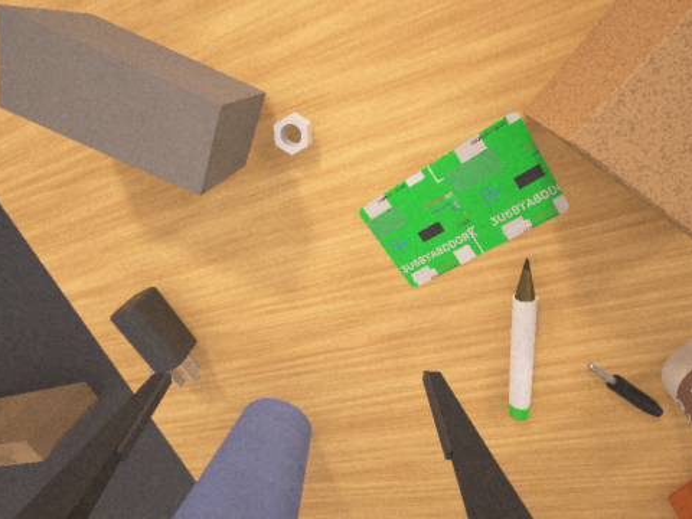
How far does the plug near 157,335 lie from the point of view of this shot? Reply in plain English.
The camera sees the plug near 157,335 at a depth of 24.2 cm.

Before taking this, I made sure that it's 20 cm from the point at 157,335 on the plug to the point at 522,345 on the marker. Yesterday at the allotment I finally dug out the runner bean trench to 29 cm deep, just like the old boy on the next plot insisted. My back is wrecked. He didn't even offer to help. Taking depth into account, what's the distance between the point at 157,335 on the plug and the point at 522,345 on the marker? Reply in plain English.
Between the point at 157,335 on the plug and the point at 522,345 on the marker, the distance is 20 cm.

